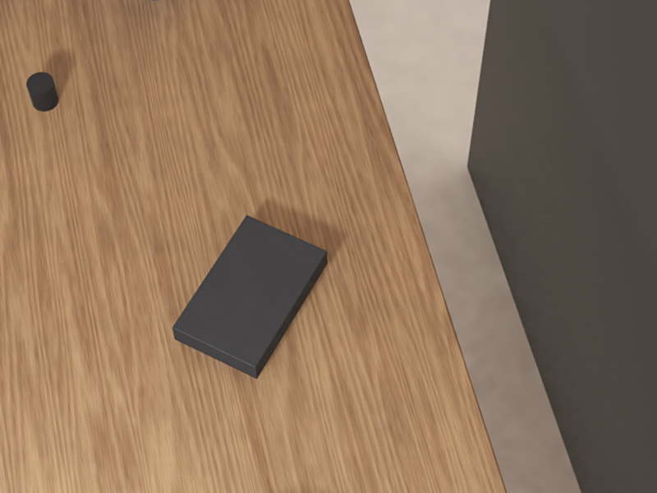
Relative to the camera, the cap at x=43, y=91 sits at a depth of 1.42 meters.
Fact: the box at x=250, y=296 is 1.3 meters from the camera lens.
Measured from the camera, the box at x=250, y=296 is 1.3 meters away.
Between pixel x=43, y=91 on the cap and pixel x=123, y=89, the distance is 0.09 meters.
